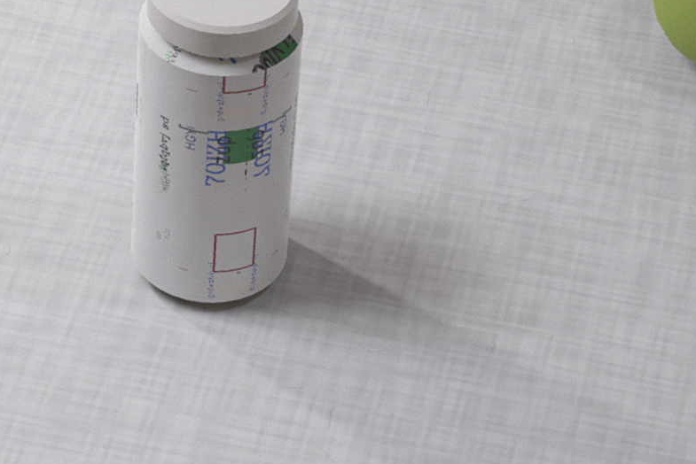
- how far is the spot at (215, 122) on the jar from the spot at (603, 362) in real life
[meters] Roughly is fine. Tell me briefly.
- Somewhere around 0.2 m.
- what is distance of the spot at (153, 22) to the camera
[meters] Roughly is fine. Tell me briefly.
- About 1.3 m from the camera.
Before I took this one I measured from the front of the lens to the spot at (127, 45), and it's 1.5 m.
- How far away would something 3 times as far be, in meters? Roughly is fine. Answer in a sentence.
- Going by the figure you gave, it's 4.5 m.
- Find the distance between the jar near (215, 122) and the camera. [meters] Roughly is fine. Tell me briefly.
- Depth: 1.3 m.
